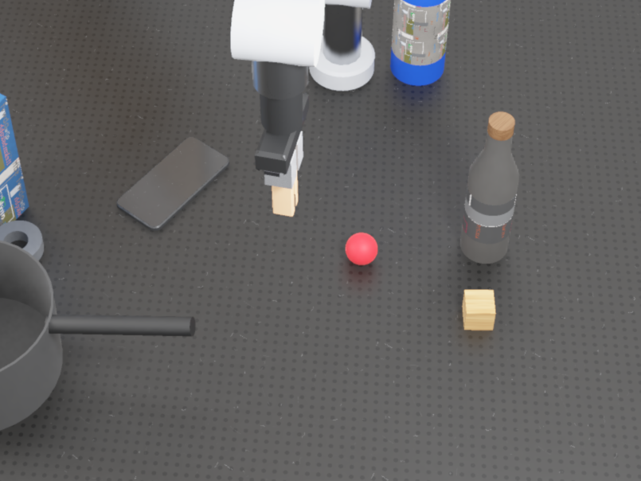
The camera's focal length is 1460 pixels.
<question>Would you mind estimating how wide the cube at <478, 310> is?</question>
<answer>0.04 metres.</answer>
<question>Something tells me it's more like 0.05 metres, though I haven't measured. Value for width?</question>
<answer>0.04 metres.</answer>
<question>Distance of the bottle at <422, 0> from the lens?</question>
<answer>1.93 metres.</answer>
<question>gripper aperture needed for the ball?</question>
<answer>0.04 metres.</answer>
